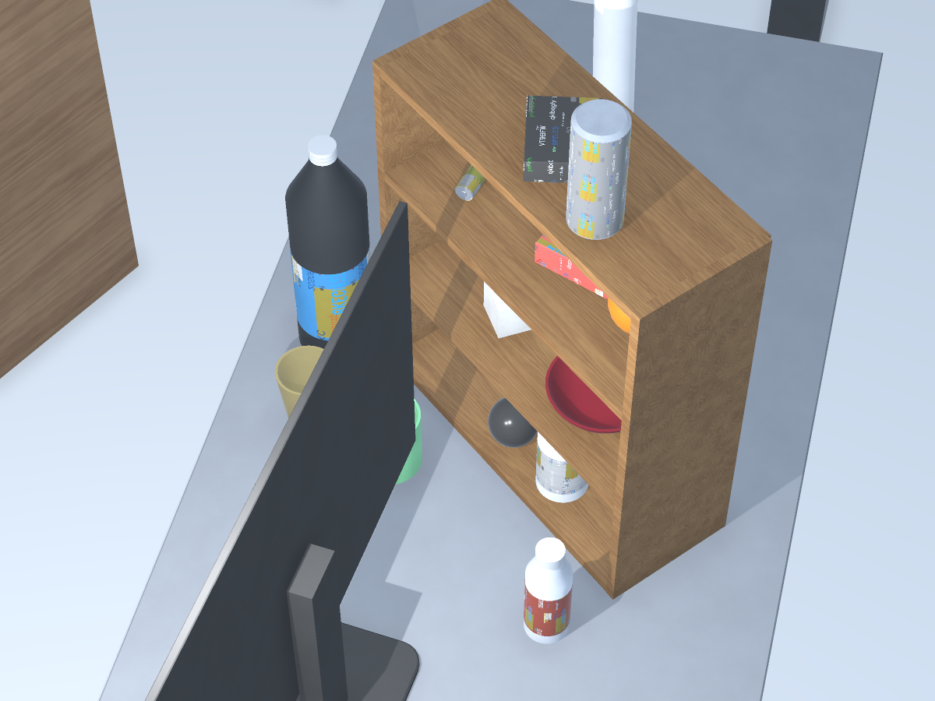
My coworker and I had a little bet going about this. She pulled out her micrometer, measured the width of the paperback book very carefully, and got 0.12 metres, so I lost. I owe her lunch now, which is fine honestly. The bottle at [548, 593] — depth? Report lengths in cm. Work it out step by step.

Actual span ~ 4.7 cm
Endpoints: (524, 589), (571, 592)
Span in the image = sqrt((571 - 524)**2 + (592 - 589)**2) = 47 px
Focal length ~ 2130 px
Distance from the camera = focal length * actual span / span in the image = 2130 * 4.7 / 47 = 213.0 cm
